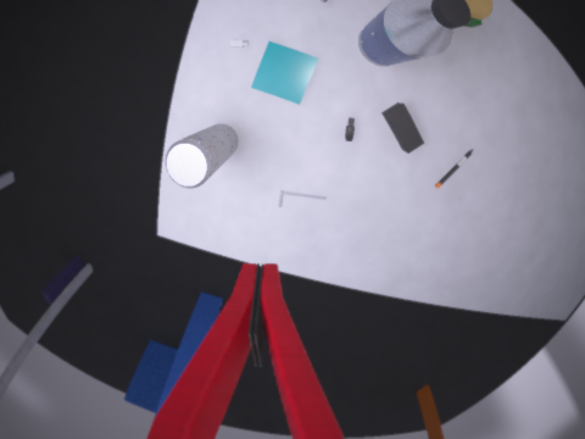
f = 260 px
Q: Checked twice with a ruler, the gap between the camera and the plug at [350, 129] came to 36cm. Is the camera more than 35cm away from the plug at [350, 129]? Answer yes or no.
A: Yes.
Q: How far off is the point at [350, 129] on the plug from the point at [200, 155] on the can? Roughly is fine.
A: 22cm.
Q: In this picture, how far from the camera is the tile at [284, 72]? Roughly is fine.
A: 33cm.
